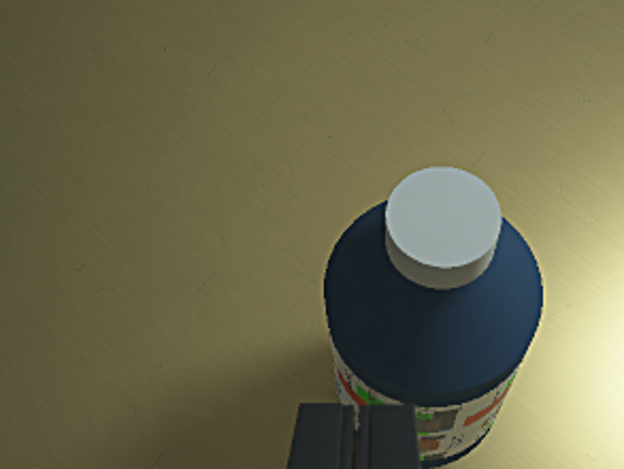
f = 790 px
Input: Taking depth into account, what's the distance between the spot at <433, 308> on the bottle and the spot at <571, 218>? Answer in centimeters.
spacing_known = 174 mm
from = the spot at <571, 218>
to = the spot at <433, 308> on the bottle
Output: 17.4 centimetres
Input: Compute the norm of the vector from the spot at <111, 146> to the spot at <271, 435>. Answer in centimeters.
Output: Approx. 16.7 centimetres
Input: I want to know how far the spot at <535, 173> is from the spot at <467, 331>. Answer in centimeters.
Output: Approx. 17.9 centimetres
